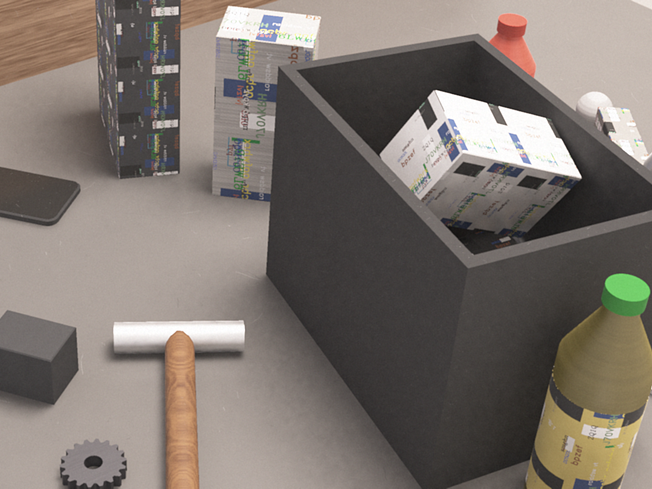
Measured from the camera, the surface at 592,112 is 1383 mm away.
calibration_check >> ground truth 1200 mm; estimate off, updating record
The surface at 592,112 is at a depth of 1200 mm.
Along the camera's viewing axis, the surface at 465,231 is 1006 mm out.
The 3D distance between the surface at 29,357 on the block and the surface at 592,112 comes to 637 mm.
